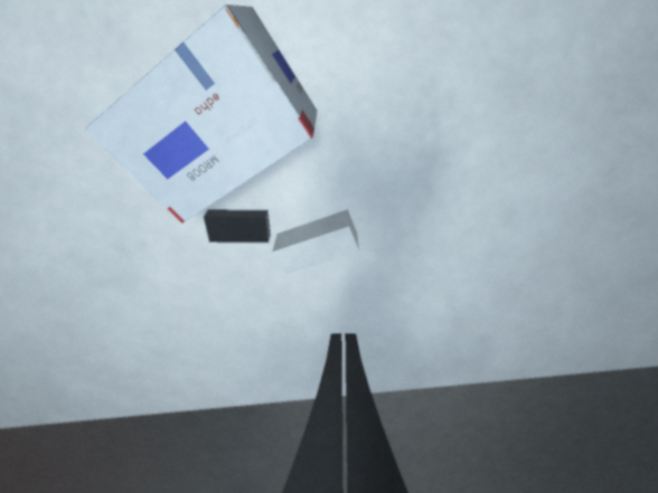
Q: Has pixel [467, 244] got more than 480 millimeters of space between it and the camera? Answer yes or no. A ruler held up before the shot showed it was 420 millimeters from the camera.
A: no
